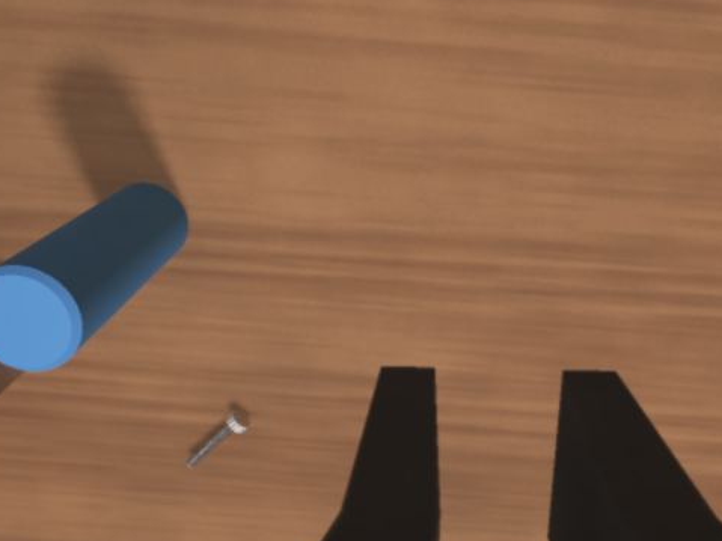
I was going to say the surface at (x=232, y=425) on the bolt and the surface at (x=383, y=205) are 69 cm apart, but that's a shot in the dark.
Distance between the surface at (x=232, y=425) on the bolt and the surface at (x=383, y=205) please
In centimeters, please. 8.4
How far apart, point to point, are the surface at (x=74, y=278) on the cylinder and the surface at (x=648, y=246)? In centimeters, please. 15.2
